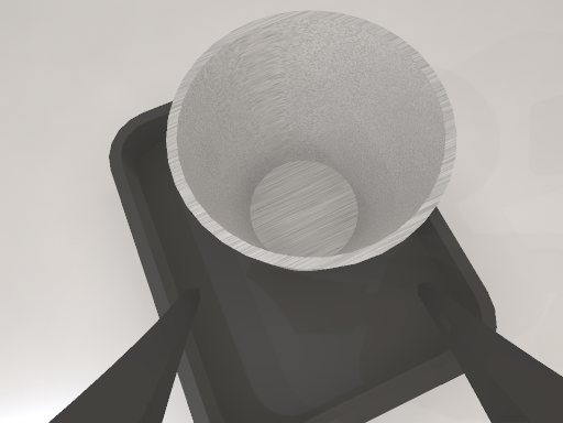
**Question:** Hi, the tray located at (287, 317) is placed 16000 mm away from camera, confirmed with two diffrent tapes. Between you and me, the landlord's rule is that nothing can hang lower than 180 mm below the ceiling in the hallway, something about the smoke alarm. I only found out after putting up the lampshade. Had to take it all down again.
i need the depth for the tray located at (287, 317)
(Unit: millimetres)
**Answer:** 16000 mm can't be right. It looks like about 173 mm.

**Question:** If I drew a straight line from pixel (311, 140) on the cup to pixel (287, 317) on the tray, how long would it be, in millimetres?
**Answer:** 81 mm

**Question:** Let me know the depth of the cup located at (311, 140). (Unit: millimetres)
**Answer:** 177 mm

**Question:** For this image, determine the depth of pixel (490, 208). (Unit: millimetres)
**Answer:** 188 mm

